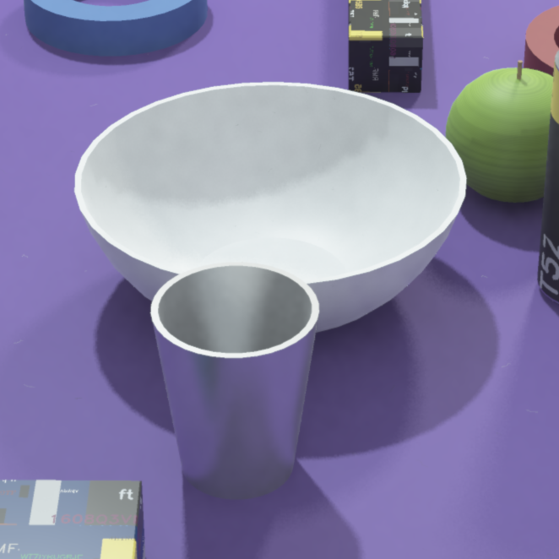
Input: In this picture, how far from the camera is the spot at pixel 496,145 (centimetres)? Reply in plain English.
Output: It's roughly 111.1 cm from the lens.
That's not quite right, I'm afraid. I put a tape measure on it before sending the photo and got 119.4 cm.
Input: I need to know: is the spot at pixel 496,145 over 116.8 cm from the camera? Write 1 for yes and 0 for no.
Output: 1
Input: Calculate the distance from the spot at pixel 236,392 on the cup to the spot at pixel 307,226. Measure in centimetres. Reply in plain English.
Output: It comes to 25.2 cm.
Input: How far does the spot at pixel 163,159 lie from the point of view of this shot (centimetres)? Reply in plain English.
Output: It's 119.8 cm away.
